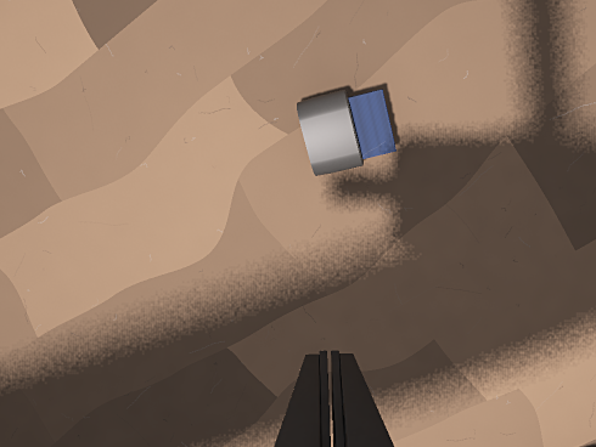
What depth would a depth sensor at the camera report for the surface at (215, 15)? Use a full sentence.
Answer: The camera sees the surface at (215, 15) at a depth of 0.22 meters.
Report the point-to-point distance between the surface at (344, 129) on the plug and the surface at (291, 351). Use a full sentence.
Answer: The straight-line distance between the surface at (344, 129) on the plug and the surface at (291, 351) is 0.103 meters.
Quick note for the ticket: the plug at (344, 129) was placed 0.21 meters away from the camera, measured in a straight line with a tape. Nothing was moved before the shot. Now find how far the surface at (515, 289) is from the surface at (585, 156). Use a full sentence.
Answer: Measured point to point, the surface at (585, 156) and the surface at (515, 289) are 0.059 meters apart.
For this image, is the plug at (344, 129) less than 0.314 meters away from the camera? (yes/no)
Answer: Yes.
